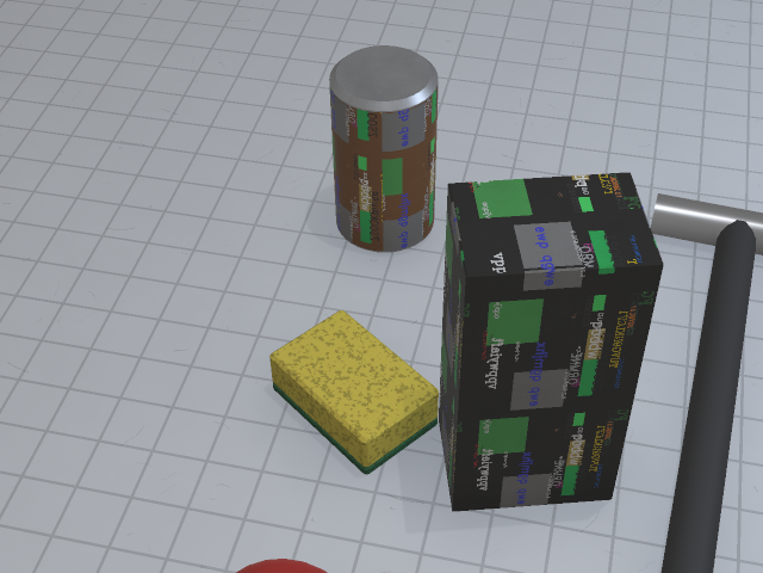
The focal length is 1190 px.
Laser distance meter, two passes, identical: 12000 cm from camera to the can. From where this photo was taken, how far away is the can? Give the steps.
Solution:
12000 cm can't be right, so I'll go by the picture.
Real span ≈ 13.3 cm
Edges: (383, 45), (383, 252)
Apparent span = 252 − 45 = 207 px
Distance from the camera = focal length × real span ÷ apparent span = 1190 × 13.3 ÷ 207 = 76.5 cm
